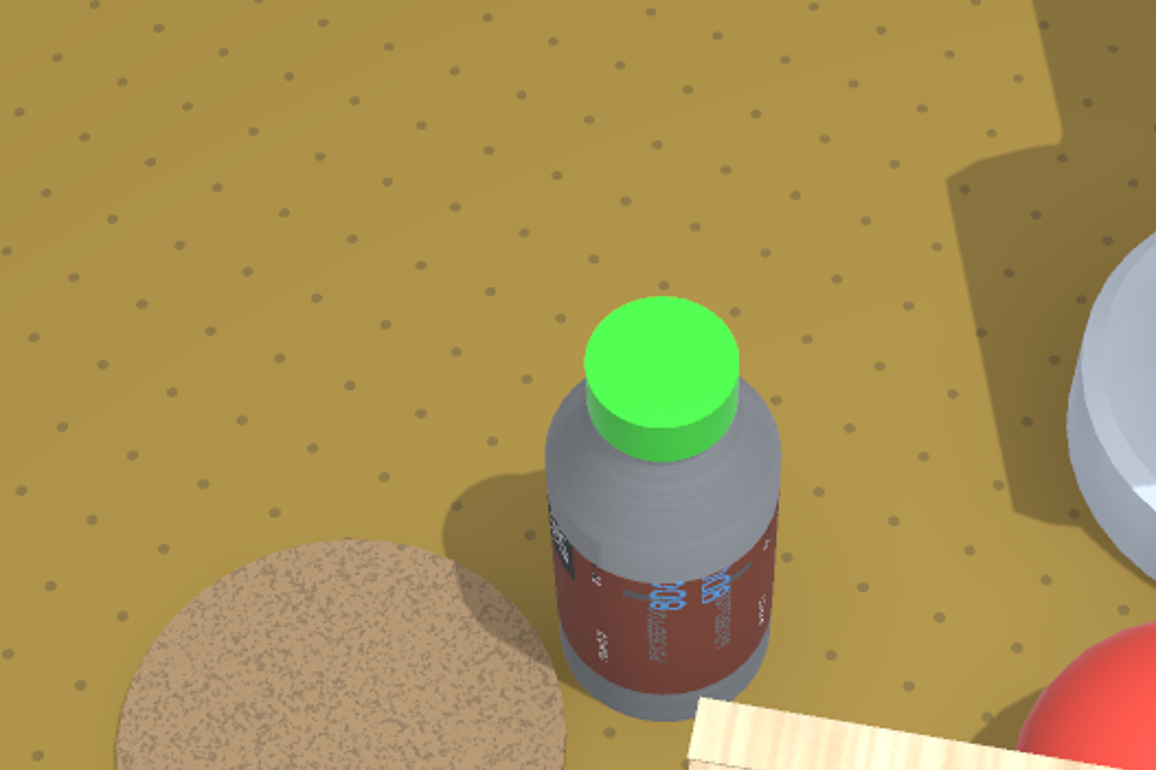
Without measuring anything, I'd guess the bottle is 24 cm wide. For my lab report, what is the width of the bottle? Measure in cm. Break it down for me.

Distance from the camera ~ 54.8 cm
Edge pixels: (549, 508), (777, 508)
Size in pixels = 777 - 549 = 228 px
Focal length ~ 2680 px
Physical size = distance from the camera * size in pixels / focal length = 54.8 * 228 / 2680 = 4.7 cm
